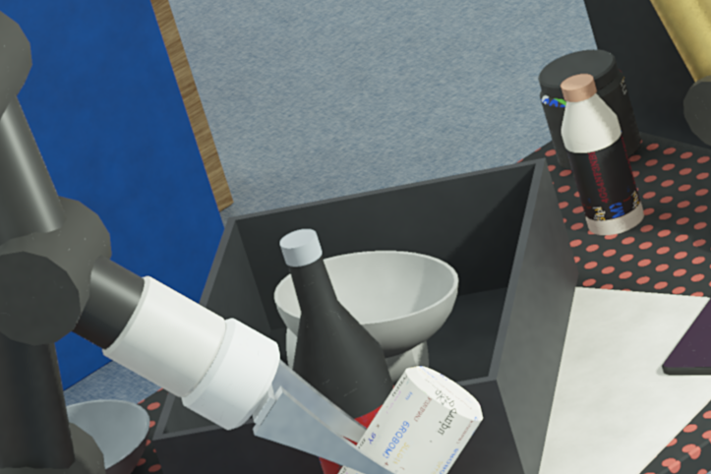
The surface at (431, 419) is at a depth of 11.7 ft.
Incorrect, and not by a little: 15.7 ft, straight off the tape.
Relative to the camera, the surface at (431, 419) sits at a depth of 15.7 ft.
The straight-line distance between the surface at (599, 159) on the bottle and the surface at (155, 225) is 9.2 ft.
